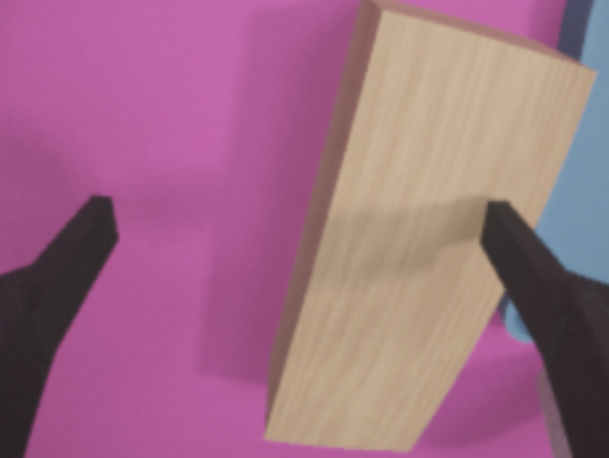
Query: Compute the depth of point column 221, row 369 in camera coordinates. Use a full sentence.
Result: The camera is separated from point column 221, row 369 by 225 millimeters.
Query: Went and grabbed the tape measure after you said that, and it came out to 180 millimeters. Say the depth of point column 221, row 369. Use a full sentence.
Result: The depth of point column 221, row 369 is 180 millimeters.
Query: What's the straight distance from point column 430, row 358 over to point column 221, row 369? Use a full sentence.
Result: The 3D distance between point column 430, row 358 and point column 221, row 369 comes to 84 millimeters.
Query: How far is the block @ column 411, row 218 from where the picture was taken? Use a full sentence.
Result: Measured from the camera, the block @ column 411, row 218 is 104 millimeters away.
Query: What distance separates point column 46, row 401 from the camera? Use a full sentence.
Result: The depth of point column 46, row 401 is 200 millimeters.
